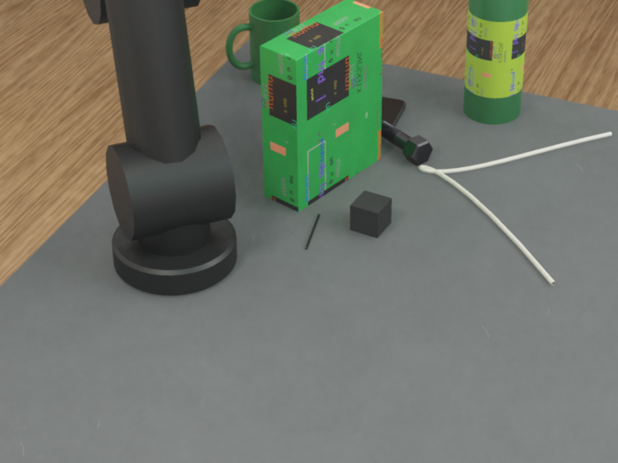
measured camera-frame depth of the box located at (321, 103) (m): 1.92
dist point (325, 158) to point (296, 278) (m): 0.18
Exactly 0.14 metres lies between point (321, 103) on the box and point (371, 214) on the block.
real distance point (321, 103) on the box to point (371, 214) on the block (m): 0.14
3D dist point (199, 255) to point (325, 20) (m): 0.32
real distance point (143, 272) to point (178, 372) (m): 0.15
